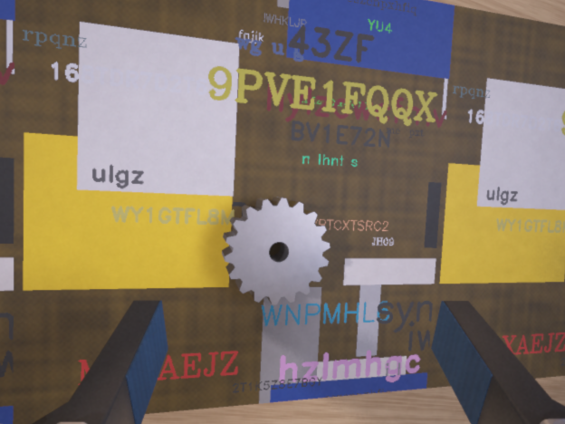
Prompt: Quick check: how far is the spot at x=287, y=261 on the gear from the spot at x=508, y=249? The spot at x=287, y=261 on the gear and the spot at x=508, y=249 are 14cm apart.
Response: It's 14cm.

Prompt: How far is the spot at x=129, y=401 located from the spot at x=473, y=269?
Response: Straight line: 19.2cm.

